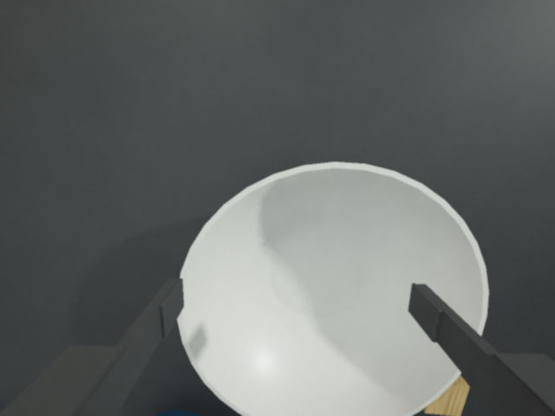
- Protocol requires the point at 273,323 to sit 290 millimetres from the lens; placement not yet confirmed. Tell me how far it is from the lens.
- ~219 millimetres.
